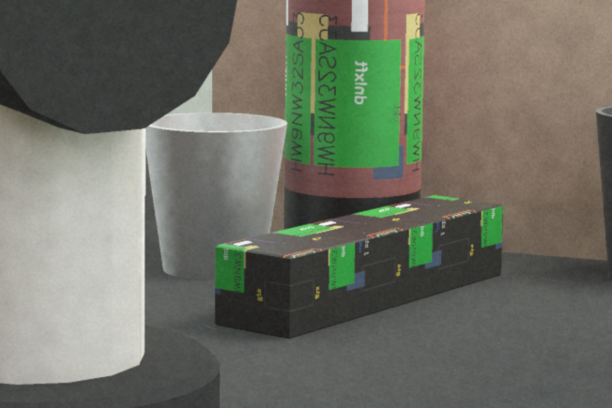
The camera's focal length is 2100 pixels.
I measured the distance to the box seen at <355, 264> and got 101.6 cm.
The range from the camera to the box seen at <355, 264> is 101.6 cm.
